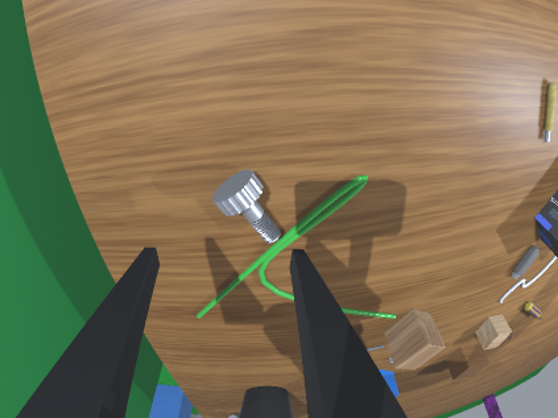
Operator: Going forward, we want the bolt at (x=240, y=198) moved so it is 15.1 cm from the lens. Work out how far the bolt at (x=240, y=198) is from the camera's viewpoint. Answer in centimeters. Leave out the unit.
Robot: 15.9
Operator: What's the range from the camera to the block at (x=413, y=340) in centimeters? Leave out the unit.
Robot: 25.4
